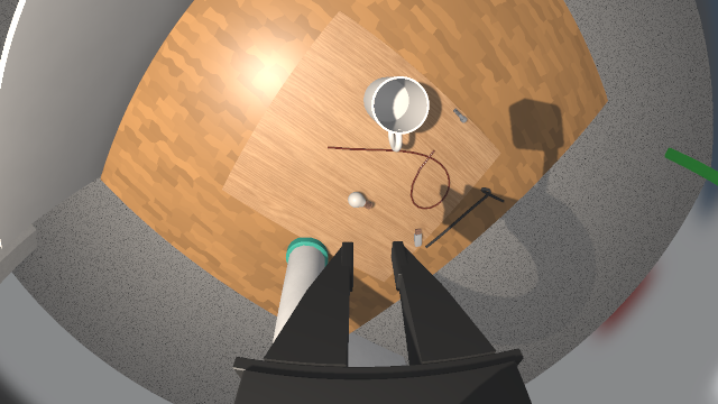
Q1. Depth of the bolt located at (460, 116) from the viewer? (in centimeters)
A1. 45.4 centimetres

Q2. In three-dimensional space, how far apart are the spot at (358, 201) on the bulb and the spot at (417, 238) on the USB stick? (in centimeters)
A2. 16.5 centimetres

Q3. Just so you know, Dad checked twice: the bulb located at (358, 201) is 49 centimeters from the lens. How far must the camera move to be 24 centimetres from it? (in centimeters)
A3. 25 centimetres

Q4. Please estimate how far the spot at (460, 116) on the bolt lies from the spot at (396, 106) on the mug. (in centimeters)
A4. 12.2 centimetres

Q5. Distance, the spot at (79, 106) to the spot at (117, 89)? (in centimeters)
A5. 9.6 centimetres

